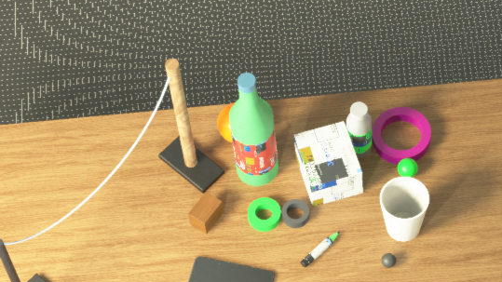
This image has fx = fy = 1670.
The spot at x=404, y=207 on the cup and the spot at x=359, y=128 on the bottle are 0.16 metres apart.
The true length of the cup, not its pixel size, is 0.11 metres.
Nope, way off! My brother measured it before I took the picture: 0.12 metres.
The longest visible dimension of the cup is 0.12 metres.
